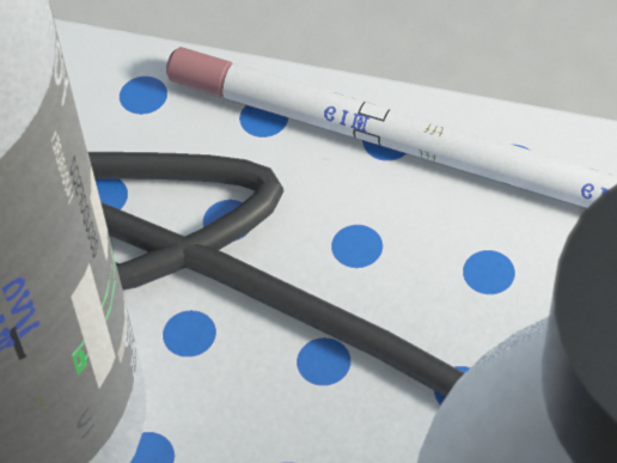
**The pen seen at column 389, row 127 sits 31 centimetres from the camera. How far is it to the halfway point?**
15.5 centimetres

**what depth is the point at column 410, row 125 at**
approx. 30.9 centimetres

